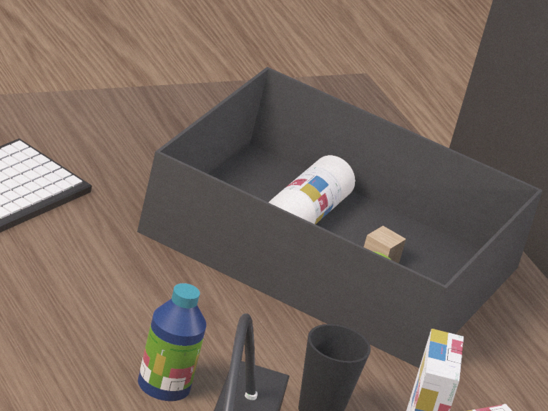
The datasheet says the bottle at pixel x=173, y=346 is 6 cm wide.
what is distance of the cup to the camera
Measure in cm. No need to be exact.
Approximately 295 cm.
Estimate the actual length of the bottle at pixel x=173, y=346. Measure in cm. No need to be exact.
Approximately 14 cm.
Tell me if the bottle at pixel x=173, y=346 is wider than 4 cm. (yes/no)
Yes.
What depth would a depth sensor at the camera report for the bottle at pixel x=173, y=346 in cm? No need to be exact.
Approximately 295 cm.
